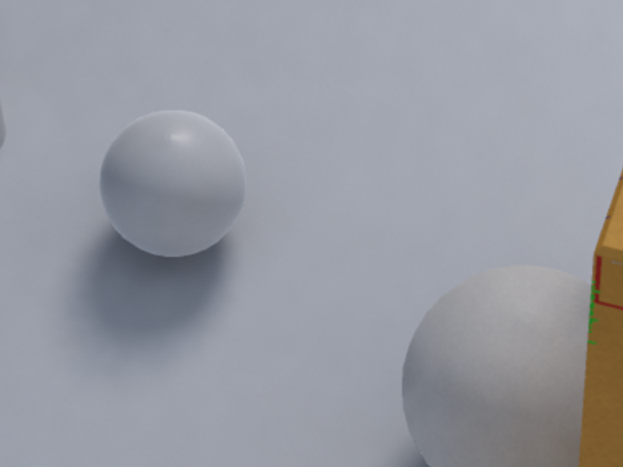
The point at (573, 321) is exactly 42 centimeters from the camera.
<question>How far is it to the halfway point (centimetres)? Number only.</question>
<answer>21</answer>
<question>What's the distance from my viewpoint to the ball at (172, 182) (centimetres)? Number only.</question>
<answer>45.7</answer>
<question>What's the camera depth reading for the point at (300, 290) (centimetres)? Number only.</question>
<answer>47</answer>
